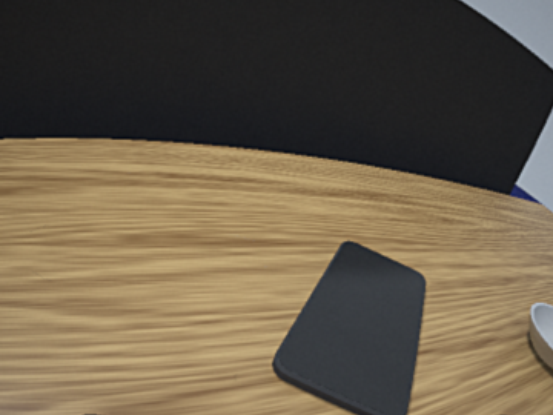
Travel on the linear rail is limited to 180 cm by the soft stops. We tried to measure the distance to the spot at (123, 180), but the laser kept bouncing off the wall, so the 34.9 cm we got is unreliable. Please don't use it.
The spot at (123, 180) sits 30.7 cm from the camera.
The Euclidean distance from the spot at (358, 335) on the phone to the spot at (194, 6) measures 42.3 cm.
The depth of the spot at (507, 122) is 69.6 cm.
